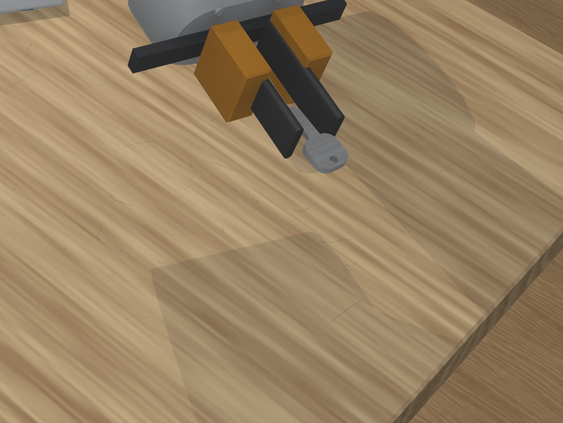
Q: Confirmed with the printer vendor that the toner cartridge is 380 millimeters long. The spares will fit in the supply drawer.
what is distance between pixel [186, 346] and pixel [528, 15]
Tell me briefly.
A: They're about 1470 millimeters apart.
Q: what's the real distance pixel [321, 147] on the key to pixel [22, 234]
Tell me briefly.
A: Roughly 245 millimeters in a straight line.
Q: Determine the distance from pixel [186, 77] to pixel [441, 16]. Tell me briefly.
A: The distance is about 179 millimeters.
